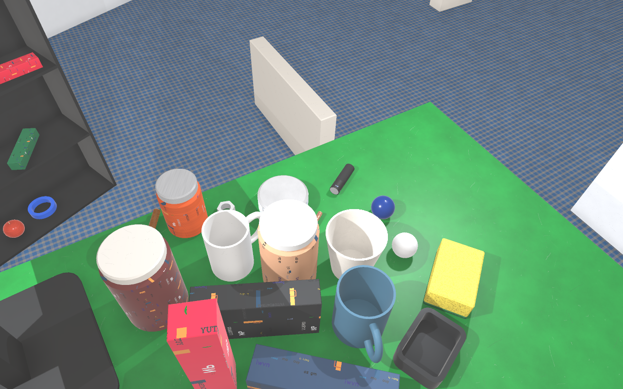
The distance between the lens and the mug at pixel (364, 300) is 65.6cm.
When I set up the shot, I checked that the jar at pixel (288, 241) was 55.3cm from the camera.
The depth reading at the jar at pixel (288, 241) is 55.3cm.
